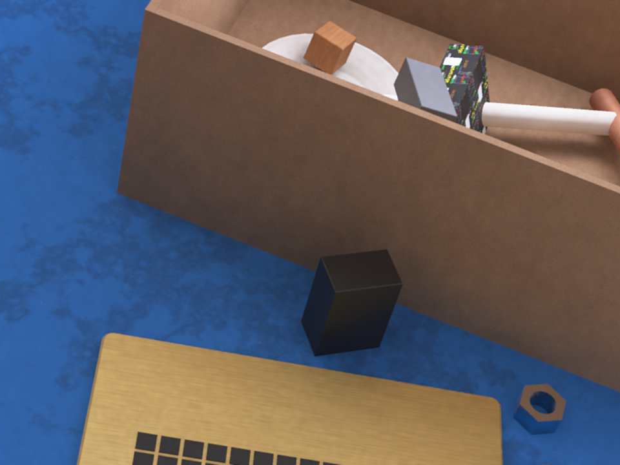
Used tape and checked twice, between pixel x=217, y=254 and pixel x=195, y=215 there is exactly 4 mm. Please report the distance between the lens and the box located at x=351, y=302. 127 cm.
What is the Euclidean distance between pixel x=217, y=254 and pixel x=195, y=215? About 4 cm, going by the photo. Is 4 mm a typo?
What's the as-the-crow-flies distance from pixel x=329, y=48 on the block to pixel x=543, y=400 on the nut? That's roughly 44 cm.
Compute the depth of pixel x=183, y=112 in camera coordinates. Estimated at 130 cm.
